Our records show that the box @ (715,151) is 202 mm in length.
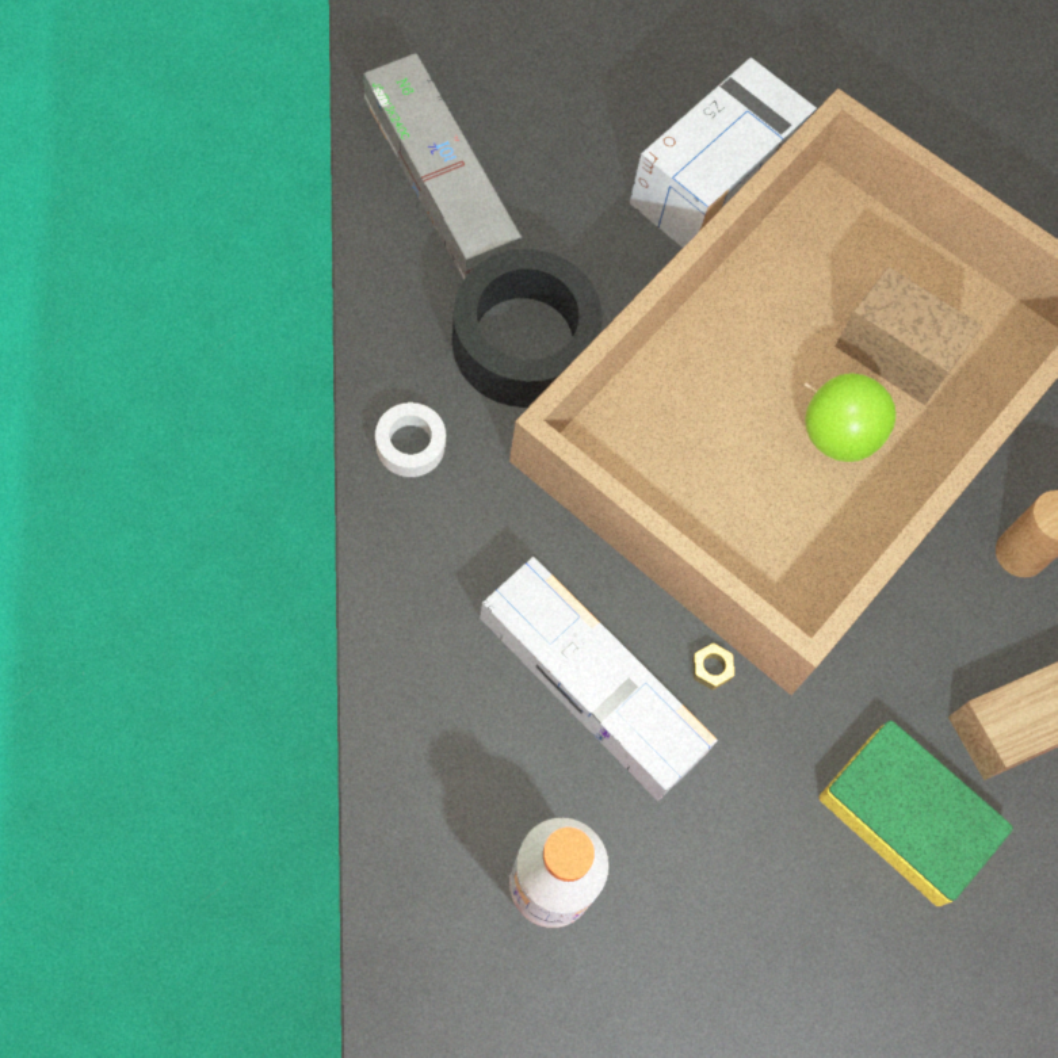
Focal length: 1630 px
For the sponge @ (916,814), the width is 100 mm.
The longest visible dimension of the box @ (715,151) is 202 mm.
